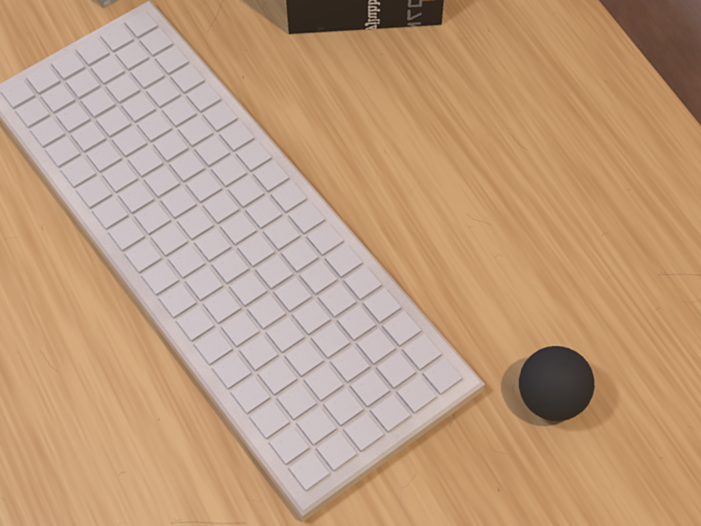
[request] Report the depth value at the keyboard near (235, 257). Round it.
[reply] 31 in
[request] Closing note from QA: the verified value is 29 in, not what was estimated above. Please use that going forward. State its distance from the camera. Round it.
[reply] 29 in
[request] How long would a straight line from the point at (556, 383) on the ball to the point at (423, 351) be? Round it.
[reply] 3 in
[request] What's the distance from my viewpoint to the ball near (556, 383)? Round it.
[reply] 26 in
